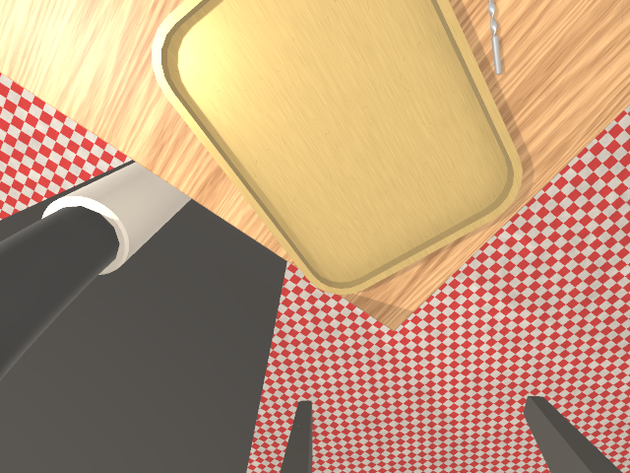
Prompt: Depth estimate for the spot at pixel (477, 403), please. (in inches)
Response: about 68.9 inches

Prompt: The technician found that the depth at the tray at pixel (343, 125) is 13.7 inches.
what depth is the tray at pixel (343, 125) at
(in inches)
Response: 13.7 inches

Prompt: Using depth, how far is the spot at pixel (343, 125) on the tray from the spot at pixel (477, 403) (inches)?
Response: about 71.7 inches

